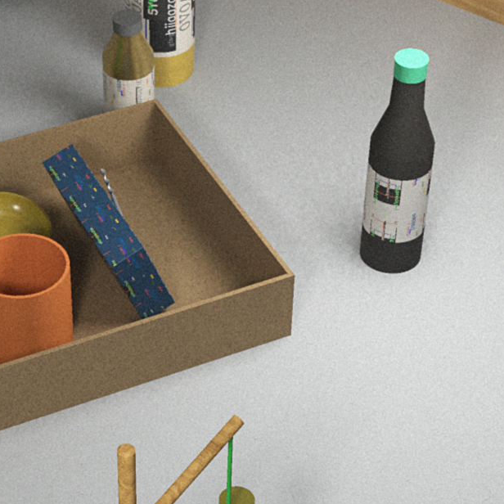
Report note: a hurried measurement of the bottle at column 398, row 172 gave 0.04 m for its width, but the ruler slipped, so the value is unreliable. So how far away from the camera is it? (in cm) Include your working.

True span ≈ 5.8 cm
Opposite edges: (368, 157), (432, 165)
Apparent span = √((432 - 368)² + (165 - 157)²) = 64 px
Focal length ≈ 1730 px
Depth = focal length · true span / apparent span = 1730 · 5.8 / 64 = 156.8 cm
